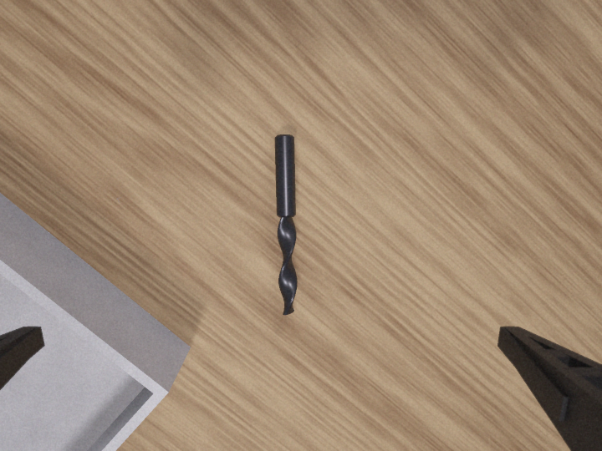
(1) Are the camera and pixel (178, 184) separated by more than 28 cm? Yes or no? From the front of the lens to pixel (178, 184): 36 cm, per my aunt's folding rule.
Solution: yes
